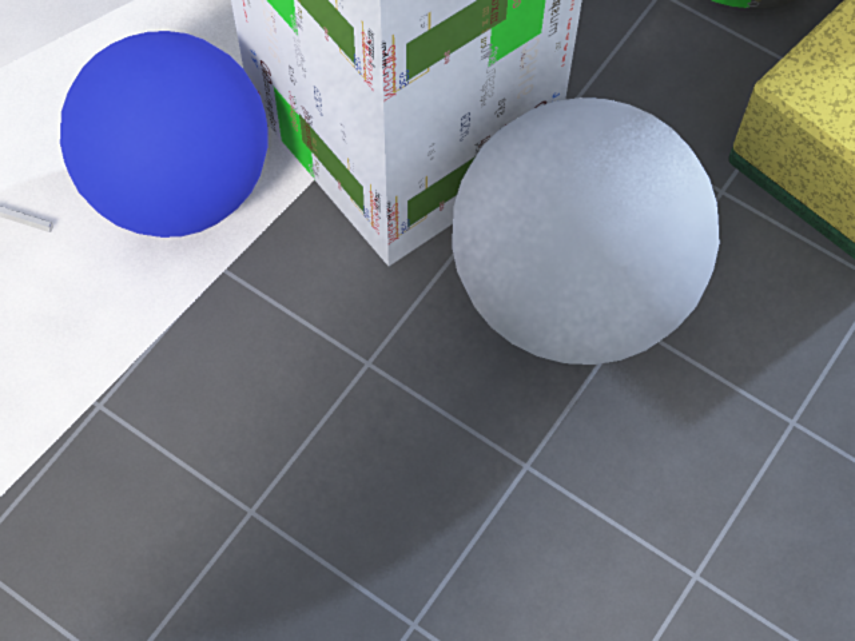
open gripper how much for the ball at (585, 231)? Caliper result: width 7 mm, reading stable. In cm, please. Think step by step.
7 mm can't be right, so I'll go by the picture.
Depth ≈ 36.9 cm
Edge pixels: (453, 231), (718, 231)
Size in pixels = 718 − 453 = 265 px
Focal length ≈ 1450 px
Real size = depth × size in pixels ÷ focal length = 36.9 × 265 ÷ 1450 = 6.7 cm
